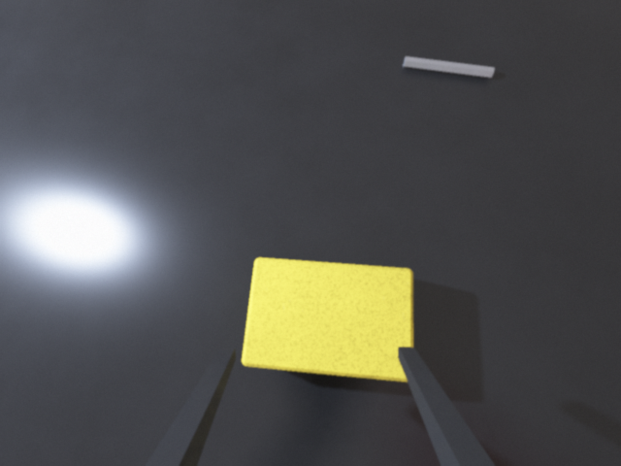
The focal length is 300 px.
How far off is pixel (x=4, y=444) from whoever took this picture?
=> 201 mm
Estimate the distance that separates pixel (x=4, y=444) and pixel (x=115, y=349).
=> 89 mm
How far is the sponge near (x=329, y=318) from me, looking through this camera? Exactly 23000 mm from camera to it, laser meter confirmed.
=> I think there's been a mix-up: it looks like 180 mm, not 23000 mm.
